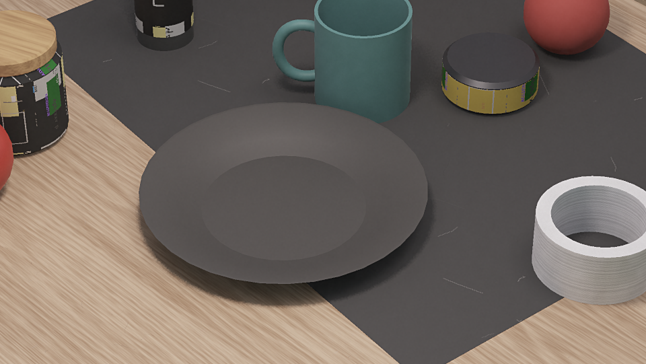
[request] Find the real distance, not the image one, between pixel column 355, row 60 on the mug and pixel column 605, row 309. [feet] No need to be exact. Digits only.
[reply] 1
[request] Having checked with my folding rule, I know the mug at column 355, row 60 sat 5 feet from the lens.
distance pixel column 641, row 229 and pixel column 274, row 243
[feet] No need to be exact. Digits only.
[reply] 1
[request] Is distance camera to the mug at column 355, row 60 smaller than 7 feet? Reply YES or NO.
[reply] YES.
